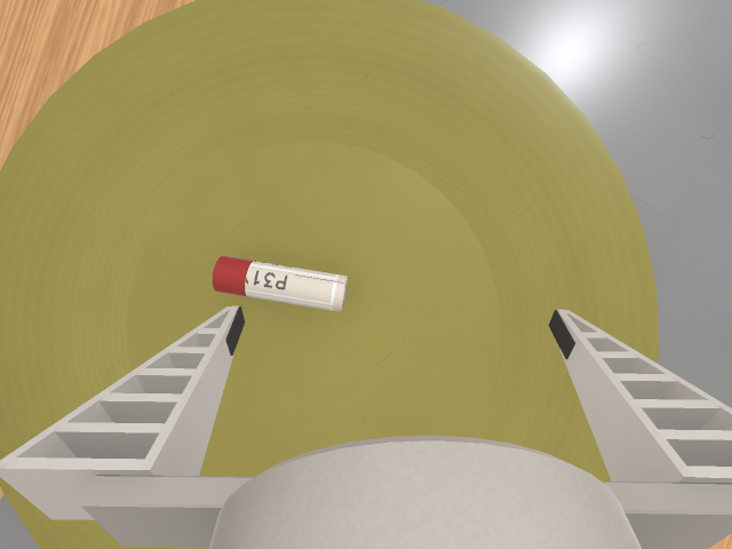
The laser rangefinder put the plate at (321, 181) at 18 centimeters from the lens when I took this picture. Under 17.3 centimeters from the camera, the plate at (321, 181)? No.
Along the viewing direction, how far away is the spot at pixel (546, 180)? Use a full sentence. The distance between the lens and the spot at pixel (546, 180) is 17 centimeters.
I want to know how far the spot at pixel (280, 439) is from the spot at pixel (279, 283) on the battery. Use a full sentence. Measured in 3D, the distance from the spot at pixel (279, 283) on the battery to the spot at pixel (280, 439) is 7.7 centimeters.
